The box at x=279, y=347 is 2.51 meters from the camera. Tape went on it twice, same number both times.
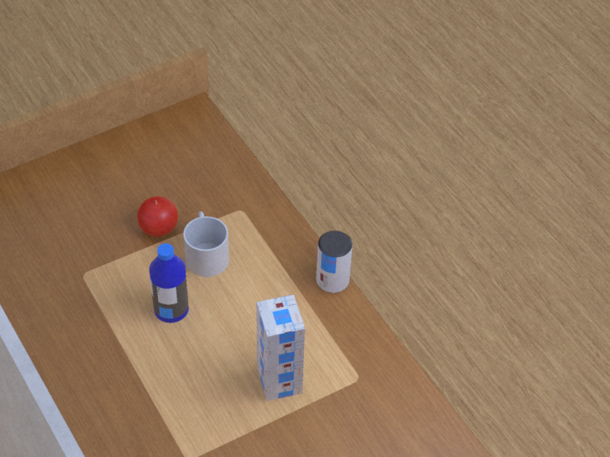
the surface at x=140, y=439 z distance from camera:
2.59 meters
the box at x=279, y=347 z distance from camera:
2.51 meters
